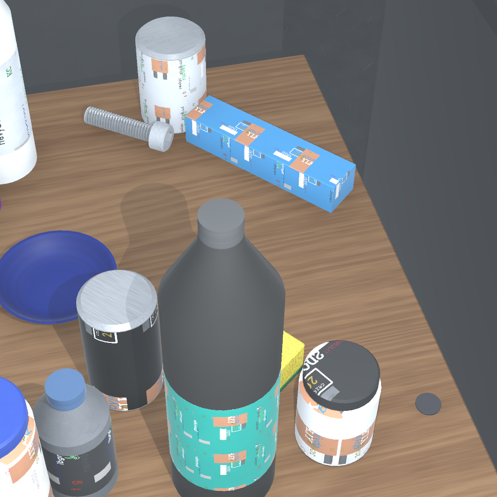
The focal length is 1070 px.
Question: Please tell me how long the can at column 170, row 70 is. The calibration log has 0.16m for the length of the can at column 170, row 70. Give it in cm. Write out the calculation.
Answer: Actual size ~ 16.0 cm, as given
Answer: 16.0 cm
